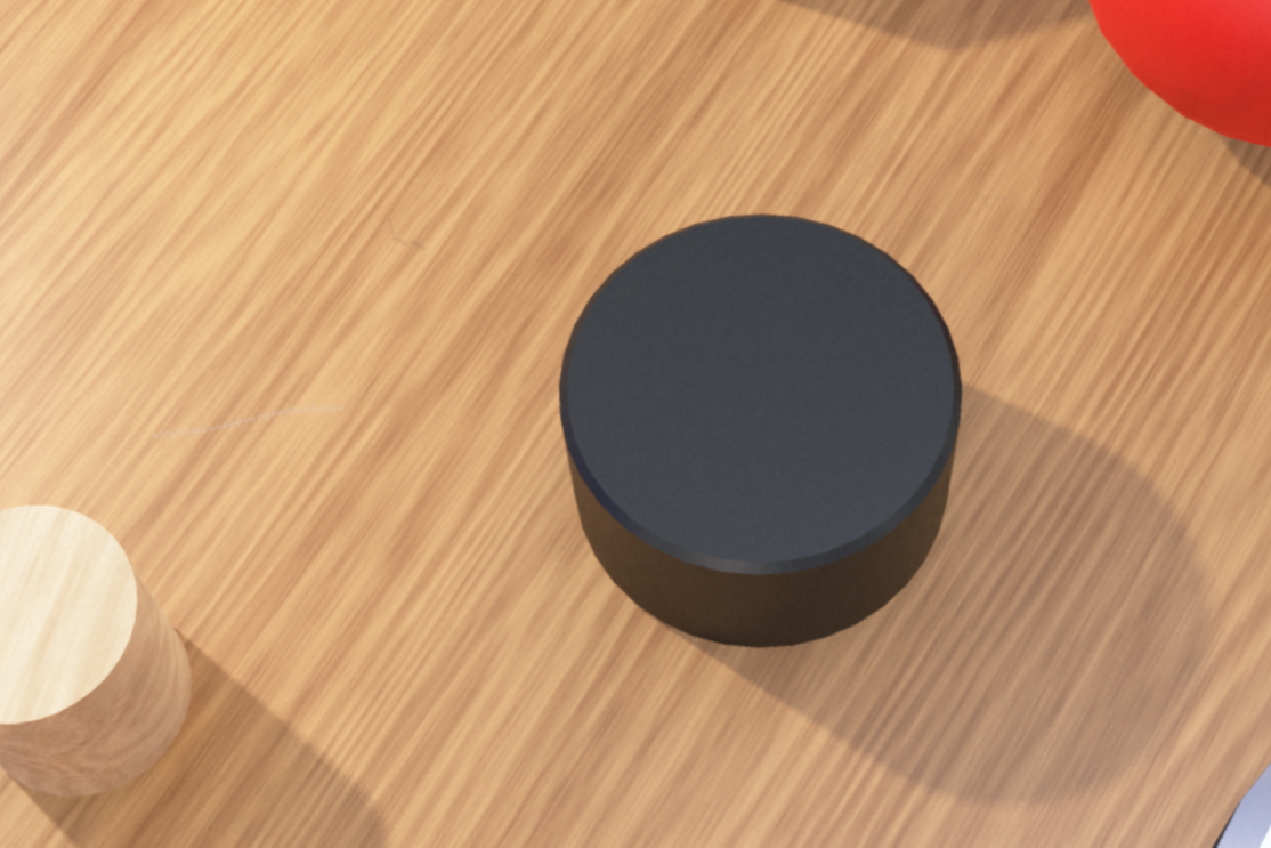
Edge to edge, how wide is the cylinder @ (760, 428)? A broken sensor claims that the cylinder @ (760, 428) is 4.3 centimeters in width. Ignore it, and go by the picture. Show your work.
Distance from the camera ~ 29.5 cm
Edges: (560, 414), (955, 447)
Apparent span = sqrt((955 - 560)**2 + (447 - 414)**2) = 396 px
Focal length ~ 2340 px
True span = distance from the camera * apparent span / focal length = 29.5 * 396 / 2340 = 5.0 cm
